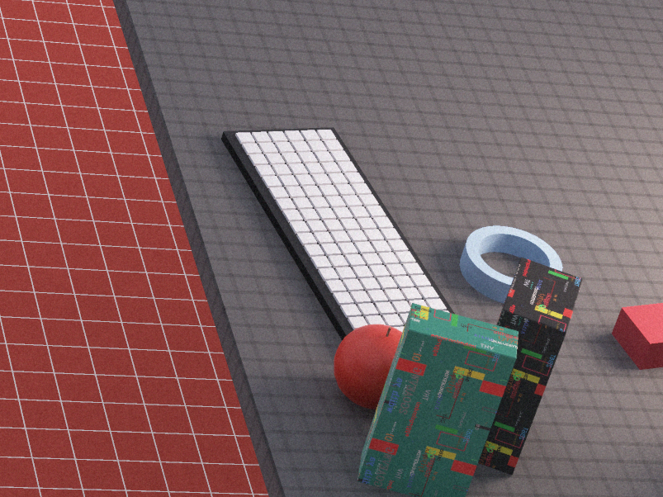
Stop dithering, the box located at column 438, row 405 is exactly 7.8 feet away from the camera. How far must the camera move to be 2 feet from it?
It works out to 5.8 feet.
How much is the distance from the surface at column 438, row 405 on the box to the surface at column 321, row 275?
It comes to 0.9 feet.
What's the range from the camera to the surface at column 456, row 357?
It's 7.7 feet away.
